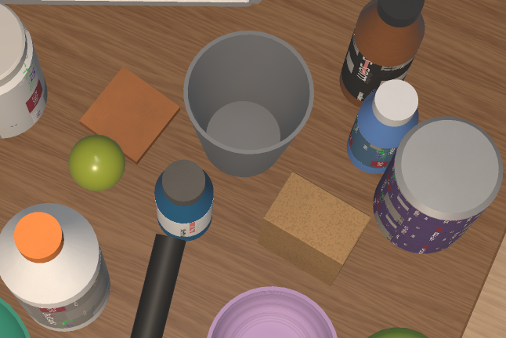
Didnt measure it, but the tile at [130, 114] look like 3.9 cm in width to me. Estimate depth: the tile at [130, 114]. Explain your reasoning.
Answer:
Actual span ≈ 5.6 cm
Edges: (101, 93), (158, 136)
Apparent span = sqrt((158 - 101)^2 + (136 - 93)^2) = 71 px
Focal length ≈ 1210 px
Distance from the camera = focal length * actual span / apparent span = 1210 * 5.6 / 71 = 95.4 cm
